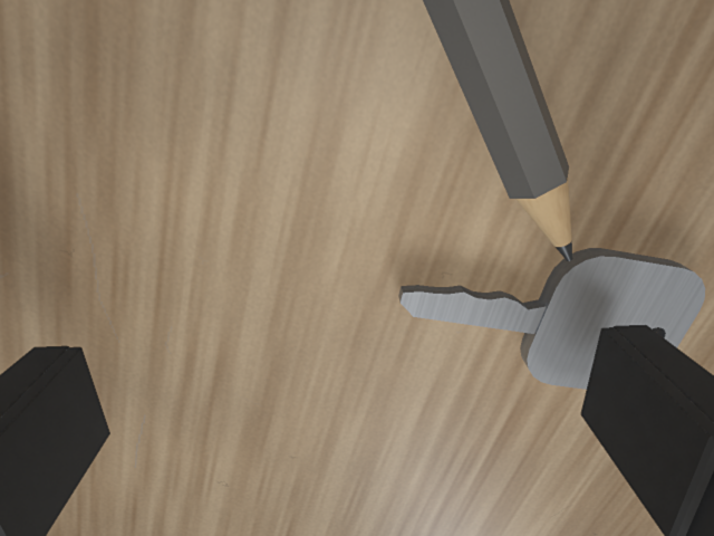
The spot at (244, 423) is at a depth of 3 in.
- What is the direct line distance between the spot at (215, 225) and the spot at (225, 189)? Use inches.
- 0.2 in
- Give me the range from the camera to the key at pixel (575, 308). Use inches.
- 2.5 in
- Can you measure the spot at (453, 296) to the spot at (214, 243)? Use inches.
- 1.4 in
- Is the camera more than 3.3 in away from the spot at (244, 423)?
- no
